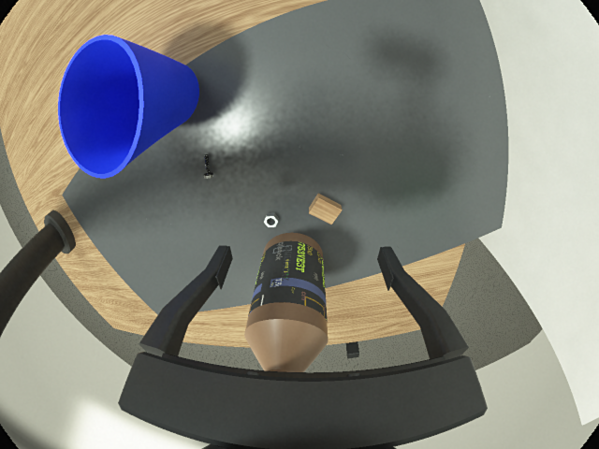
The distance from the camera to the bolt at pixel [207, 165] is 19 cm.
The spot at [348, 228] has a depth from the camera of 23 cm.
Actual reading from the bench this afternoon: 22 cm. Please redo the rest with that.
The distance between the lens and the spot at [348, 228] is 22 cm.
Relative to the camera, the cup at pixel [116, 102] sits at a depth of 12 cm.
